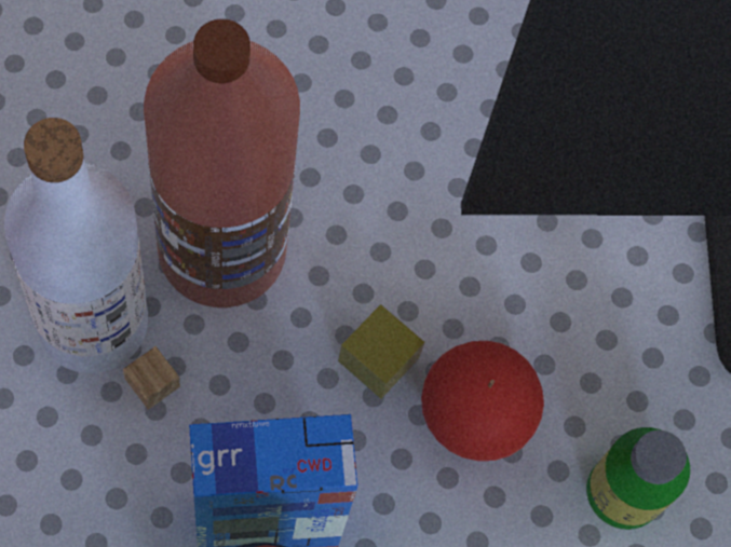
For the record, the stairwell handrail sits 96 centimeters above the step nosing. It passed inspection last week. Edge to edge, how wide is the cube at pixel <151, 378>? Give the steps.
Depth ≈ 118.7 cm
Edge pixels: (134, 390), (169, 365)
Span in pixels = √((169 - 134)² + (390 - 365)²) = 43 px
Focal length ≈ 1830 px
Actual span = depth × span in pixels / focal length = 118.7 × 43 / 1830 = 2.8 cm
